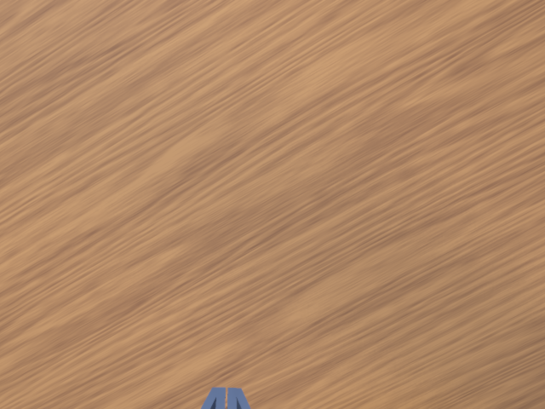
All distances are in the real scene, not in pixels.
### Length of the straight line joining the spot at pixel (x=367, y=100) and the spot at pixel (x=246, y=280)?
Roughly 0.14 metres.

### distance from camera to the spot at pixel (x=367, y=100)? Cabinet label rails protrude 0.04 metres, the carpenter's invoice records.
0.243 metres or so.

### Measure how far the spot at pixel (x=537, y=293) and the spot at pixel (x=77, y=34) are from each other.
I get 0.346 metres.

